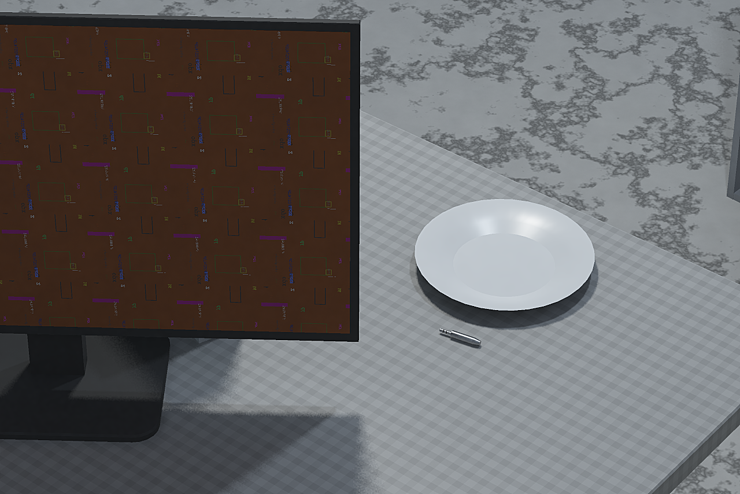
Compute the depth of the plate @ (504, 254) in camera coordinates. 2.97 metres
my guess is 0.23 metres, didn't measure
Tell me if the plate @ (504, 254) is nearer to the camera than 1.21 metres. no
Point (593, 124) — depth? 4.64 metres
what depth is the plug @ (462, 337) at 2.86 metres
